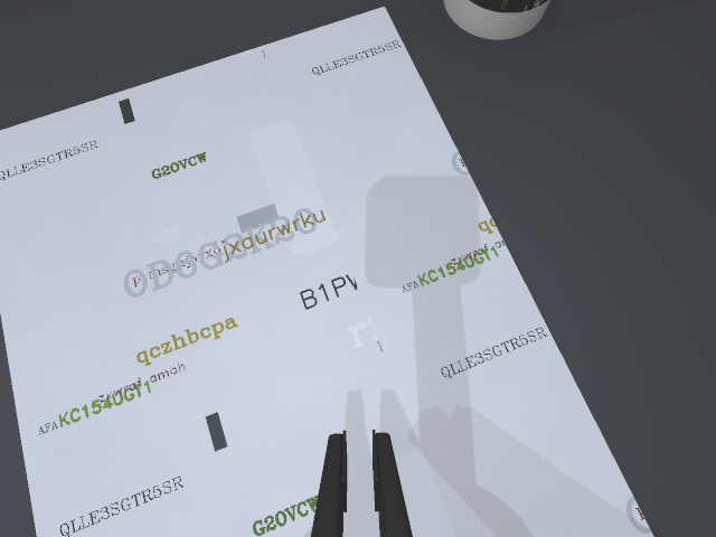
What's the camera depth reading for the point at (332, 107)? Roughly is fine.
~7 in

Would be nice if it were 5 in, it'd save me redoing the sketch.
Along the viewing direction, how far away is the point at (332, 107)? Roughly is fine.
~7 in

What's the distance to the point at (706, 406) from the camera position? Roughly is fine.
~6 in

